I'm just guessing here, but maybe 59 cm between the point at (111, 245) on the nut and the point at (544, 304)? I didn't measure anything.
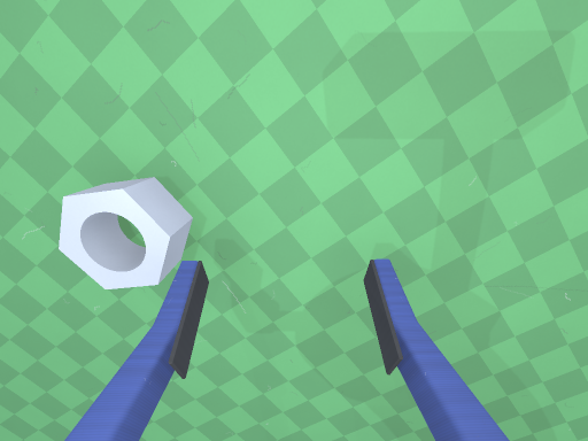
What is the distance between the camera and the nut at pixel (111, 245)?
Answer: 11.1 cm.
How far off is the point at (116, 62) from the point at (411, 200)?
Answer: 12.1 cm.
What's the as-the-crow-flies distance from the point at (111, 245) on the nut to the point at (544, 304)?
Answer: 19.3 cm.
